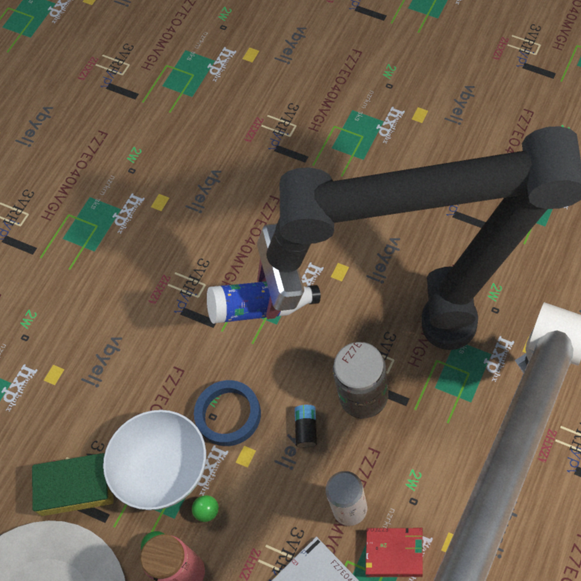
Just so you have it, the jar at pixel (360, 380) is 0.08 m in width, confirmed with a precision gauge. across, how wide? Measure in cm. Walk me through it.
Real span ~ 8.0 cm (your figure)
There's nothing to calculate: the width is 8.0 cm.
